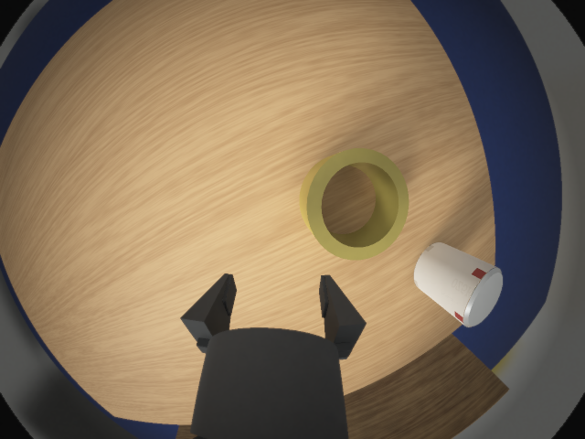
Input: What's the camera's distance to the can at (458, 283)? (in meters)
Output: about 0.169 meters
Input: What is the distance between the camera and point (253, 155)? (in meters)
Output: about 0.206 meters
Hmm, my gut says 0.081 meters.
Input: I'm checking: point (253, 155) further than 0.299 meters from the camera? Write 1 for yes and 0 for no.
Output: 0
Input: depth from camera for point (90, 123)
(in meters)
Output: about 0.17 meters
